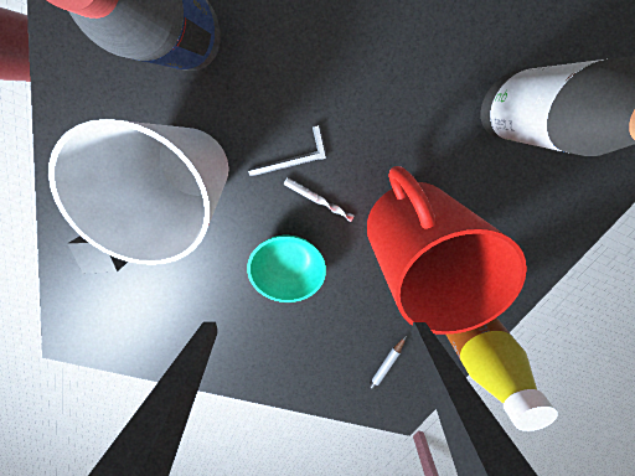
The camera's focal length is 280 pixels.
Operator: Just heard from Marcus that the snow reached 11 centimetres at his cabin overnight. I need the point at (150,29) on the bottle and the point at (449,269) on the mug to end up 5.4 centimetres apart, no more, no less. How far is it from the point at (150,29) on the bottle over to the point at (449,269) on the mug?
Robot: approx 28.4 centimetres
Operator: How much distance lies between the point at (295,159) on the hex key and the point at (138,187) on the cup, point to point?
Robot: Roughly 13.3 centimetres in a straight line.
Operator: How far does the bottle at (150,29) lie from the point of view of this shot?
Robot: I'd say 13.9 centimetres.
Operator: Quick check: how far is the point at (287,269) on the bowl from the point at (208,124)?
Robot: Straight line: 16.3 centimetres.
